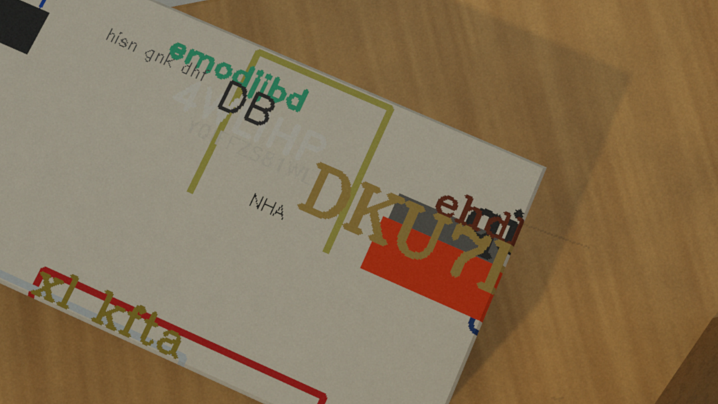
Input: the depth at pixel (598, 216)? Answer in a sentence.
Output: Pixel (598, 216) sits about 28.4 cm away.
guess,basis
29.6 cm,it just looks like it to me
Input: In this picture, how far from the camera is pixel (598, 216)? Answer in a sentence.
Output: I'd estimate 28.4 cm.
